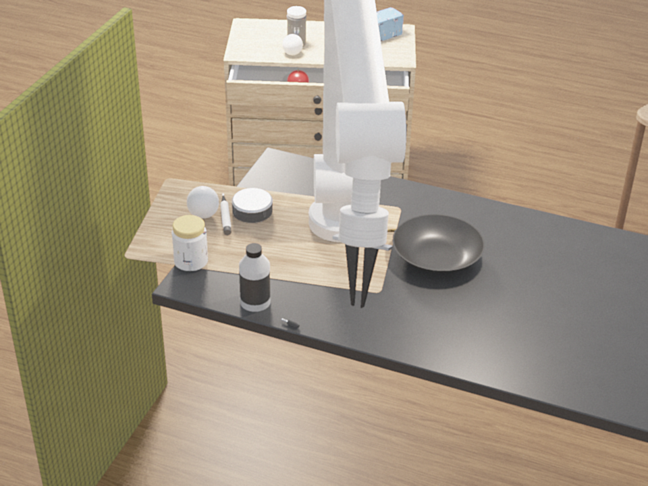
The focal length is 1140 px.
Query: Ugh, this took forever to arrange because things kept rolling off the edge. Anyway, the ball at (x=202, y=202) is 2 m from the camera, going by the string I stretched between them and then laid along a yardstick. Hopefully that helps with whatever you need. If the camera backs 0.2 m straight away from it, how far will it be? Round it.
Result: 2.2 m
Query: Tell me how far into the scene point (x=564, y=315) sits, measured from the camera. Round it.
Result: 1.8 m
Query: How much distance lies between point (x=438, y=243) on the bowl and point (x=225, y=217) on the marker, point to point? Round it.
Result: 0.4 m
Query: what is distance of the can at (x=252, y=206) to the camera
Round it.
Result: 2 m
